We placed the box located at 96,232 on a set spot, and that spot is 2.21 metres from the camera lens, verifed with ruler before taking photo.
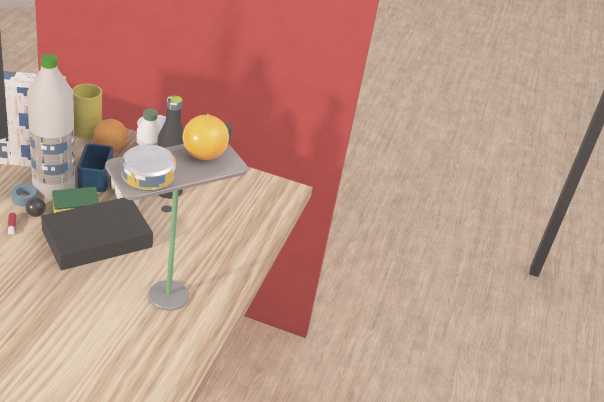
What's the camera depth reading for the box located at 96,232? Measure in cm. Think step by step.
Depth ~ 221.0 cm (given)
Answer: 221.0 cm
